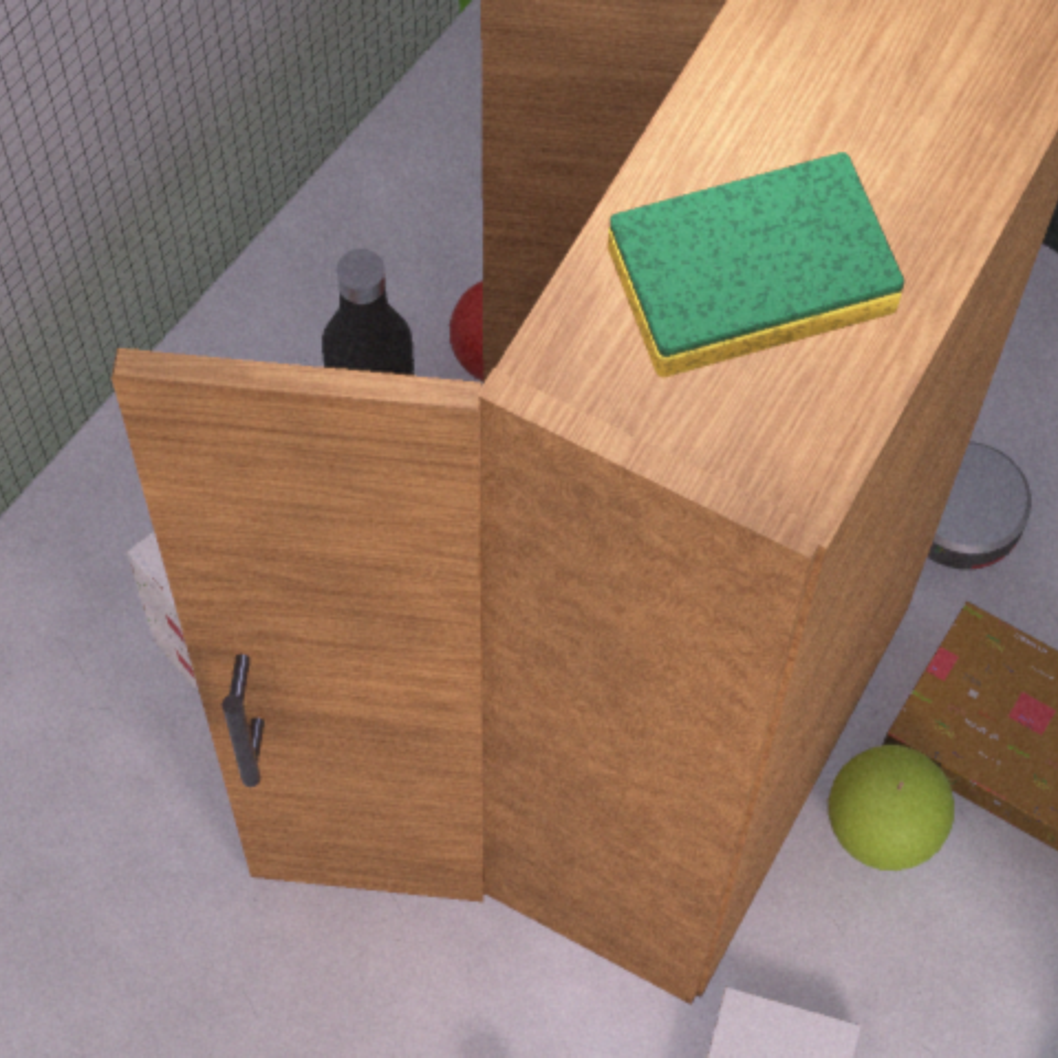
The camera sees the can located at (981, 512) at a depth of 175.1 centimetres.
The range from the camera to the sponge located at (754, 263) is 105.6 centimetres.
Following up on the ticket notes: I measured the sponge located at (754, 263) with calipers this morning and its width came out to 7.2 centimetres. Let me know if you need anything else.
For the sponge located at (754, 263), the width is 7.2 centimetres.
